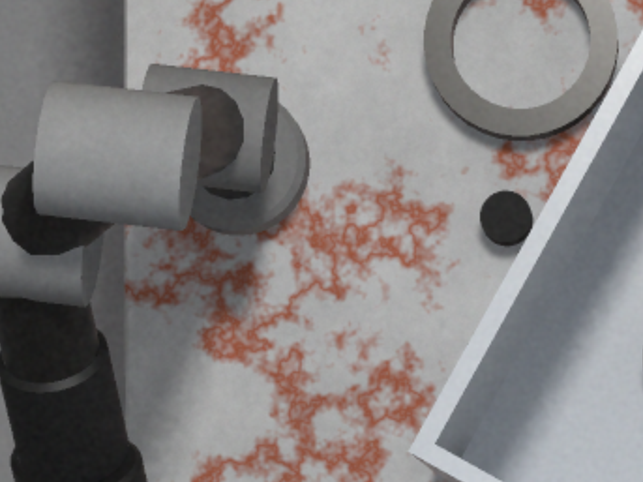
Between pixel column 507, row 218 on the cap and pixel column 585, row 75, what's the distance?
9 cm.
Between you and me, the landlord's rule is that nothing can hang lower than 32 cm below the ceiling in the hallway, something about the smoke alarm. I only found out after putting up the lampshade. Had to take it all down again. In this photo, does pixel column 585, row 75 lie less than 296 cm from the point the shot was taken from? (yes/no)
Yes.
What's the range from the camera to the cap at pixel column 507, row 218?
229 cm.
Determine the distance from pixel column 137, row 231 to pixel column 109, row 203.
48 cm.
